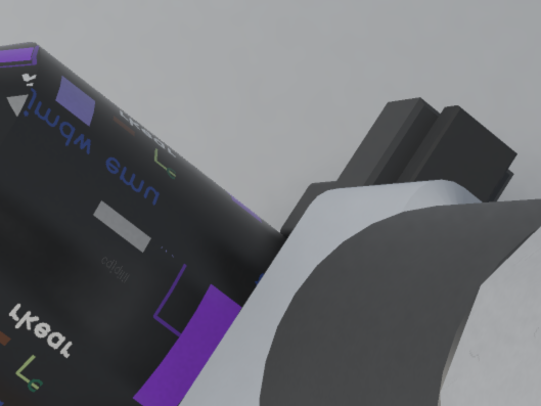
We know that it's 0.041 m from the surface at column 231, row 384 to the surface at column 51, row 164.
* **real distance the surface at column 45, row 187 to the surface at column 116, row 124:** 0.017 m
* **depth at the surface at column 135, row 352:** 0.335 m
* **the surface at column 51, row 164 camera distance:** 0.332 m
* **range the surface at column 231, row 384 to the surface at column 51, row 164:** 0.041 m
